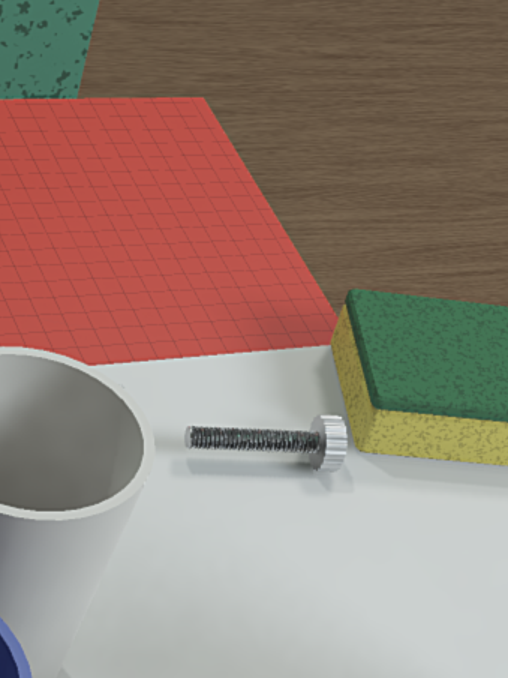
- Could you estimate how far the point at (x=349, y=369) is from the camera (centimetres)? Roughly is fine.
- 75 centimetres
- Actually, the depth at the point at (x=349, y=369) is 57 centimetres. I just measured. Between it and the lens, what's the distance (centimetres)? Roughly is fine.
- 57 centimetres
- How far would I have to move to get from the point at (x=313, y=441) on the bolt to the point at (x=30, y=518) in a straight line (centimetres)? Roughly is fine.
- 15 centimetres
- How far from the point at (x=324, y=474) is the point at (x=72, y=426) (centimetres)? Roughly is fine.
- 11 centimetres
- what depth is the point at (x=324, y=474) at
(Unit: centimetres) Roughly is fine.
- 55 centimetres
